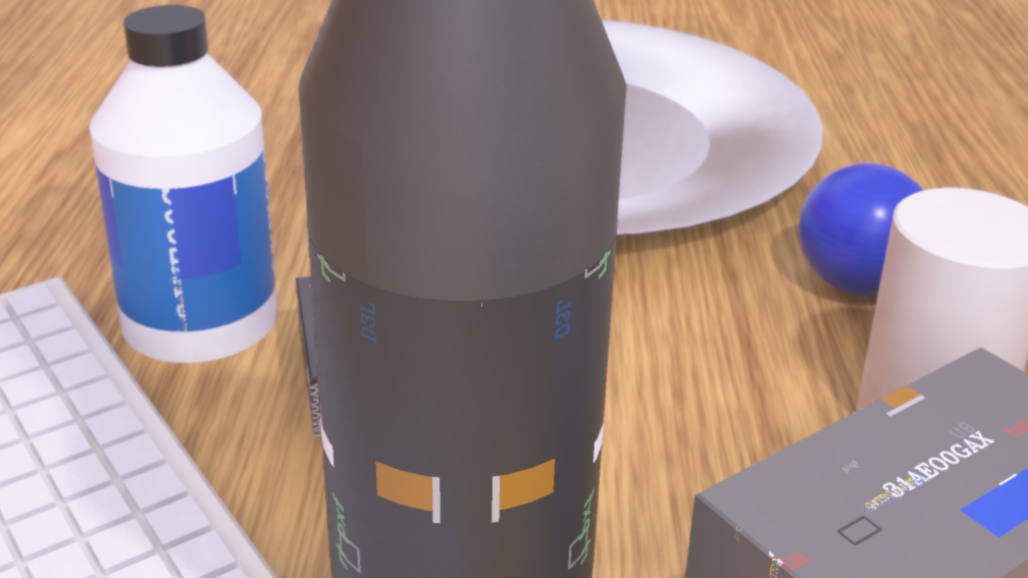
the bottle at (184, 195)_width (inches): 2.5
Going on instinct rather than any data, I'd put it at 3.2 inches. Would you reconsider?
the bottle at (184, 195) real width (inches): 2.5
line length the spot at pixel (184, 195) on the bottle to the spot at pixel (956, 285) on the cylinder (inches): 10.8
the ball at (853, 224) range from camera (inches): 20.6
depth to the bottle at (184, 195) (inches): 18.7
